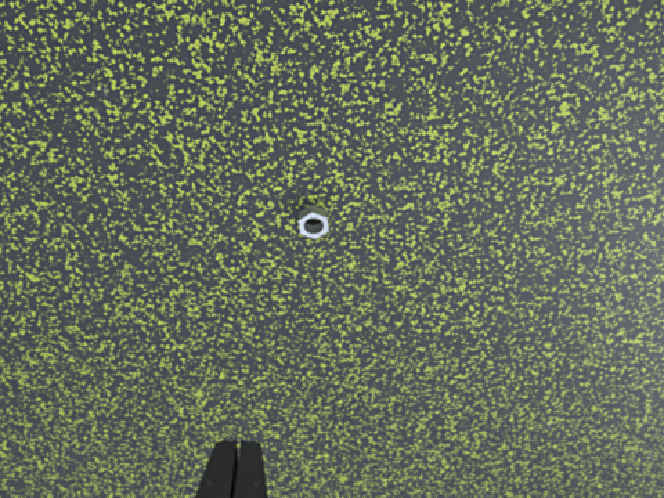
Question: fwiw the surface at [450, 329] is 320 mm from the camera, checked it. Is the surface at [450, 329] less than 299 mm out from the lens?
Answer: no

